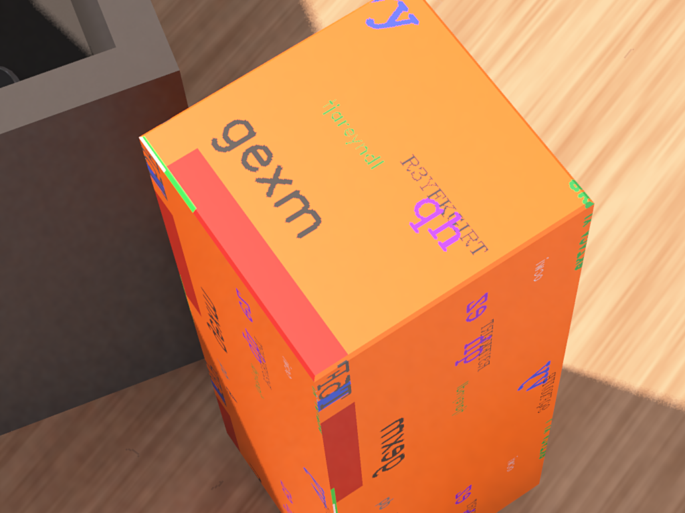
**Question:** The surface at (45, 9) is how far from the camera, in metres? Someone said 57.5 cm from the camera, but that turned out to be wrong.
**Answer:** 0.625 meters

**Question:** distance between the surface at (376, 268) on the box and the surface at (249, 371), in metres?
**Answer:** 0.077 meters

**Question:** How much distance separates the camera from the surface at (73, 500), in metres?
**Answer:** 0.551 meters

